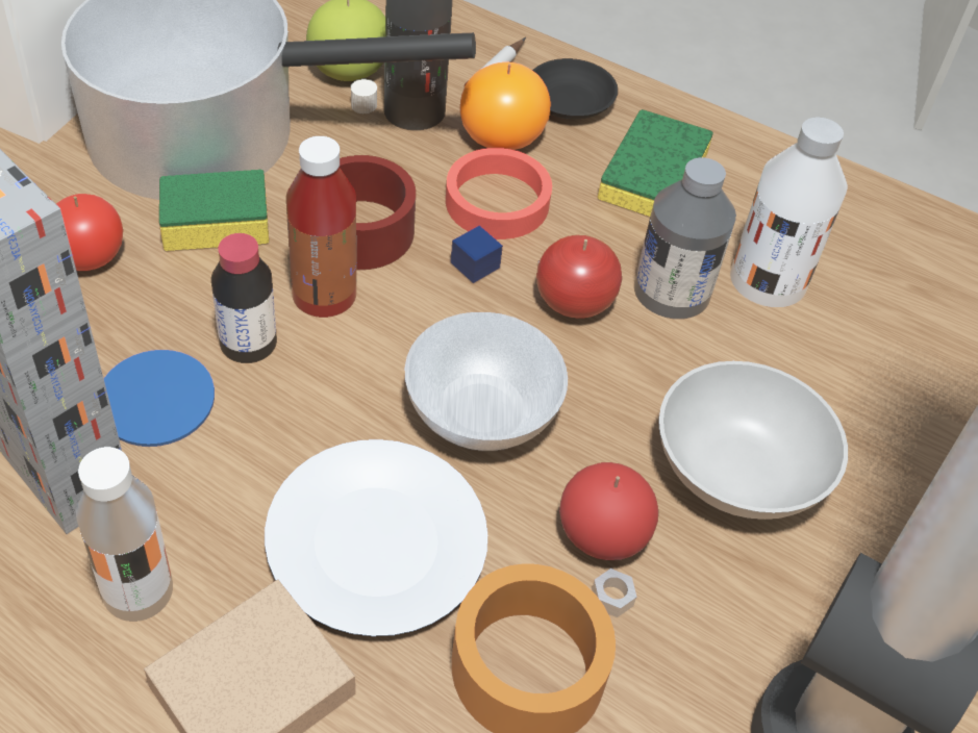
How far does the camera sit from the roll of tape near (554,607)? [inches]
31.5
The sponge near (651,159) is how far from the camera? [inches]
42.9
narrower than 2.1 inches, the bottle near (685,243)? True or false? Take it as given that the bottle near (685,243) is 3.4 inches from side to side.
False.
